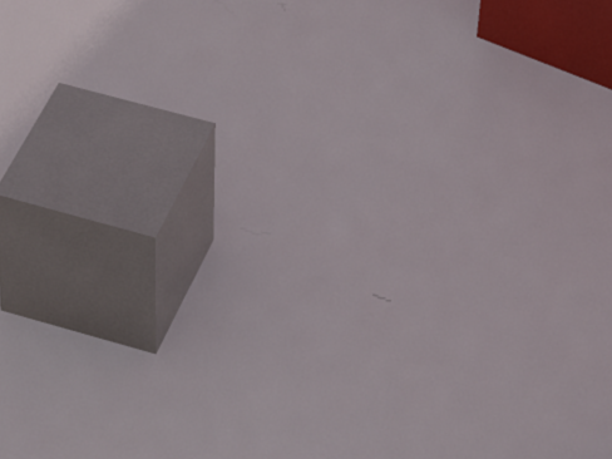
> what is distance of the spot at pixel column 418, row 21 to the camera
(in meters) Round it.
0.79 meters
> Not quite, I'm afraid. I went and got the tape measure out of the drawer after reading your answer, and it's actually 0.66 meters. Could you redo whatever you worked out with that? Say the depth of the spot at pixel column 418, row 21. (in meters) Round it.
0.66 meters
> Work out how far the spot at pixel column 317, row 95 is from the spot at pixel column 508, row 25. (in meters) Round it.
0.05 meters
